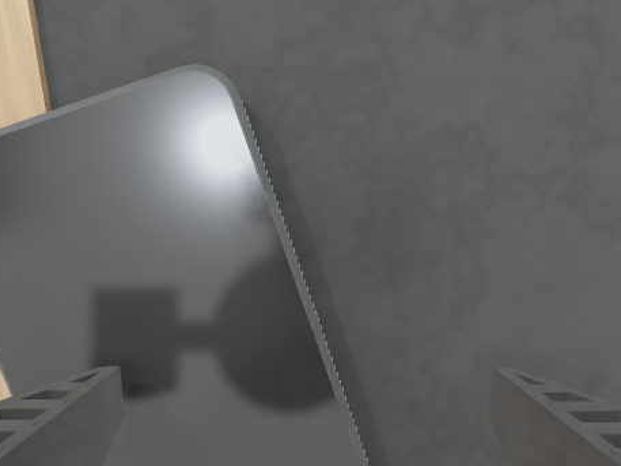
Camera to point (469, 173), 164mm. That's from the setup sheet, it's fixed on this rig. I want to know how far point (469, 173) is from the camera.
164mm
